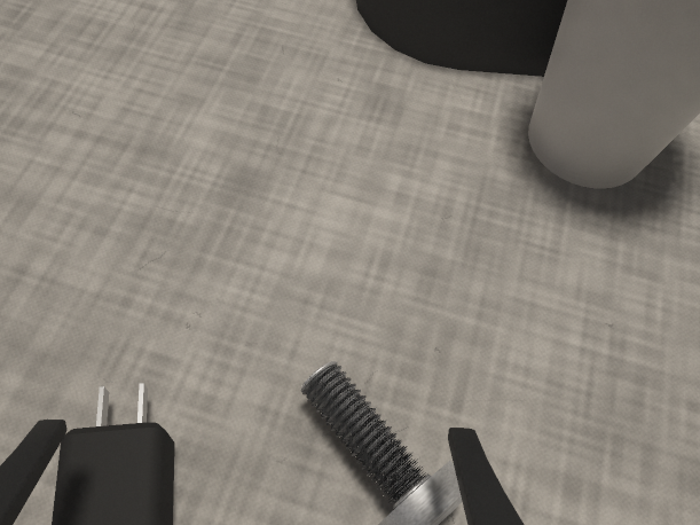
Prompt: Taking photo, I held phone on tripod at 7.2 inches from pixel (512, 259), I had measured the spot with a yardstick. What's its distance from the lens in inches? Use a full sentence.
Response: In camera coordinates, pixel (512, 259) has a depth of 7.2 inches.

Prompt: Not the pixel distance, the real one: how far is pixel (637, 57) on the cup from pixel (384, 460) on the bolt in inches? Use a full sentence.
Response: The direct distance between pixel (637, 57) on the cup and pixel (384, 460) on the bolt works out to 4.4 inches.

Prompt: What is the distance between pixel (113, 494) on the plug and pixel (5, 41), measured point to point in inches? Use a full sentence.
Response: In the real scene, pixel (113, 494) on the plug and pixel (5, 41) are separated by 6.5 inches, point to point.

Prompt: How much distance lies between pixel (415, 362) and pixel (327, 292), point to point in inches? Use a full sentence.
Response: Between pixel (415, 362) and pixel (327, 292), the distance is 1.2 inches.

